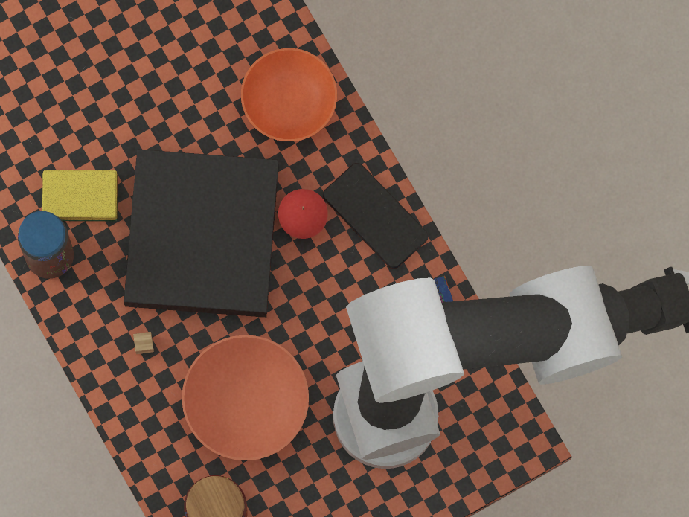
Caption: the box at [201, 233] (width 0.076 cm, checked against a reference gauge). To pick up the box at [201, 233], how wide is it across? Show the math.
0.076 cm can't be right, so I'll go by the picture.
Depth ≈ 410.4 cm
Edges: (130, 227), (272, 238)
Size in the image = sqrt((272 - 130)^2 + (238 - 227)^2) = 142 px
Focal length ≈ 3030 px
Physical size = depth * size in the image / focal length = 410.4 * 142 / 3030 = 19.2 cm
